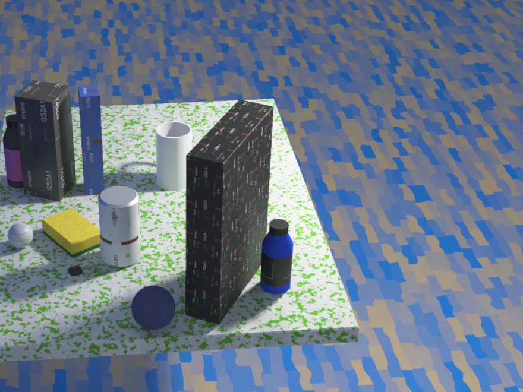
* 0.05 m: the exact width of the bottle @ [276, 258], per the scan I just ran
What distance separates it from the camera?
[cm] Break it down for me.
Actual size = 5.0 cm (your figure)
Opposite edges: (262, 255), (292, 257)
Size in the image = √((292 − 262)² + (257 − 255)²) = 30 px
Focal length ≈ 1020 px
Depth = focal length × actual size / size in the image = 1020 × 5.0 / 30 = 170.0 cm
